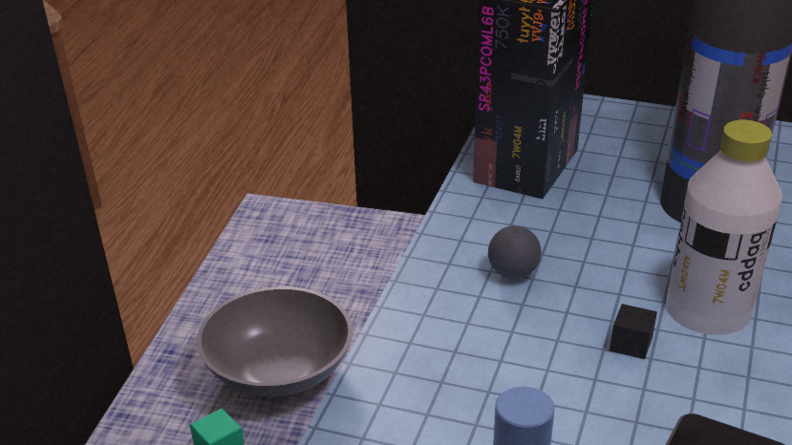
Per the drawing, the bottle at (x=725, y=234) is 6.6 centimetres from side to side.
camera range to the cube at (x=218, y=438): 72.9 centimetres
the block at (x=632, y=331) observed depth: 81.1 centimetres
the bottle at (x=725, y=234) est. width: 6.6 centimetres
